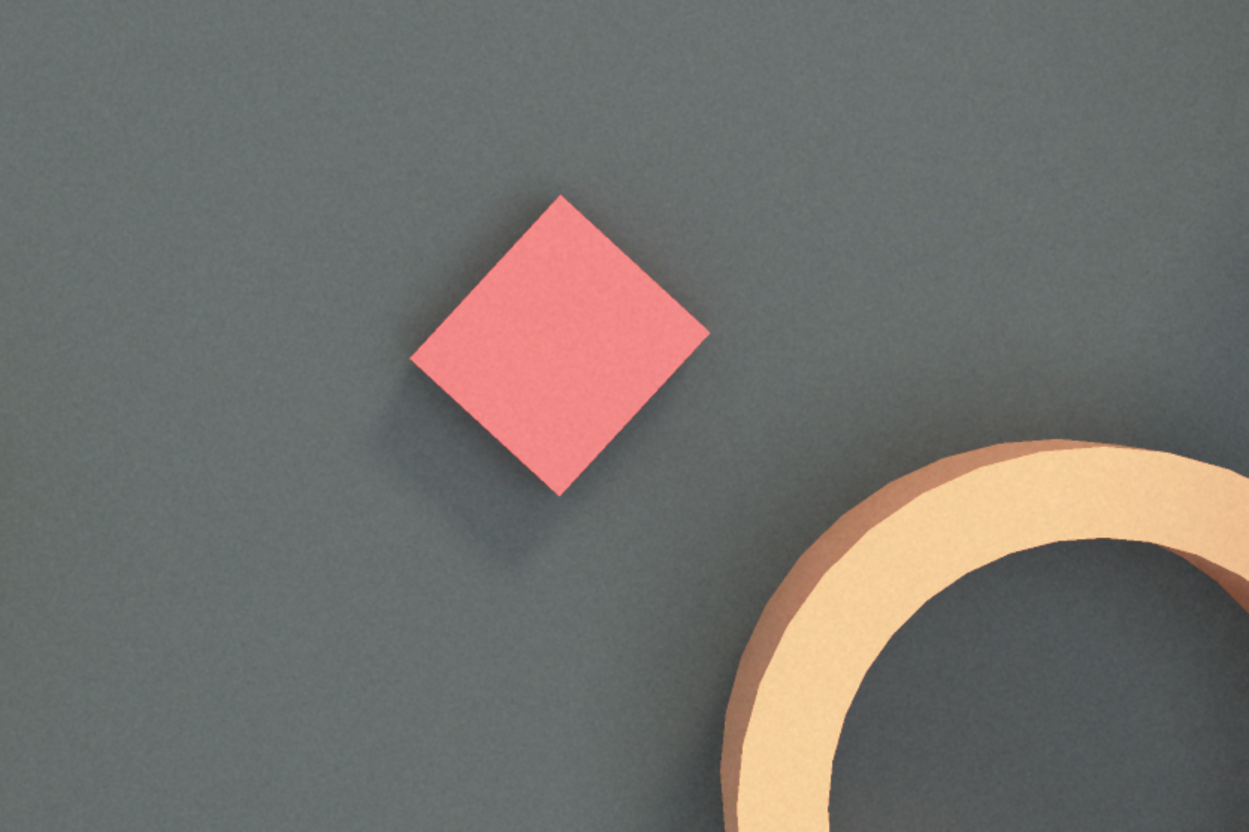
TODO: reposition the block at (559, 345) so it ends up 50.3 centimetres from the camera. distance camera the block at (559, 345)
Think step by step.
True size: about 3.2 cm
Opposite edges: (485, 426), (634, 264)
Apparent size = sqrt((634 - 485)^2 + (426 - 264)^2) = 220 px
Focal length: about 3880 px
Depth = focal length * true size / apparent size = 3880 * 3.2 / 220 = 56.4 cm
